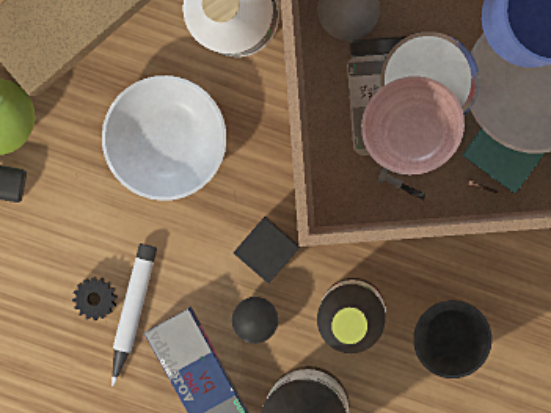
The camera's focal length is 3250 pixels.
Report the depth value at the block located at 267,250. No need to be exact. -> 295cm
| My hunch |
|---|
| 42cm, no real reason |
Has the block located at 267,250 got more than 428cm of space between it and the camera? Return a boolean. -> False
